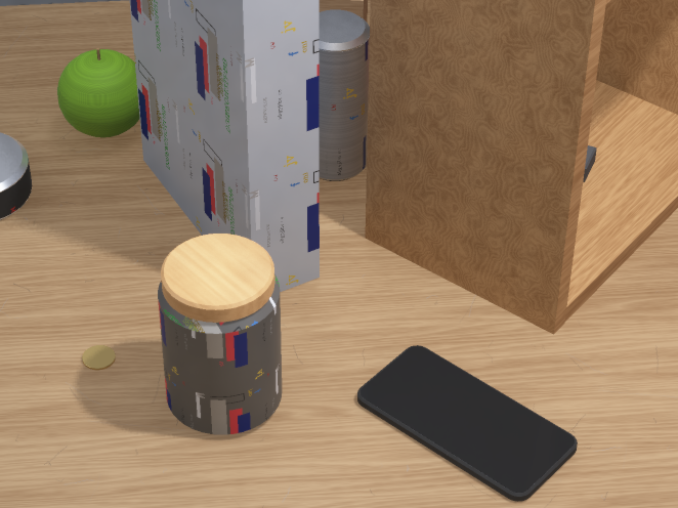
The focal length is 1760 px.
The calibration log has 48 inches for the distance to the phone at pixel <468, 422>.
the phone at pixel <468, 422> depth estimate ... 48 inches
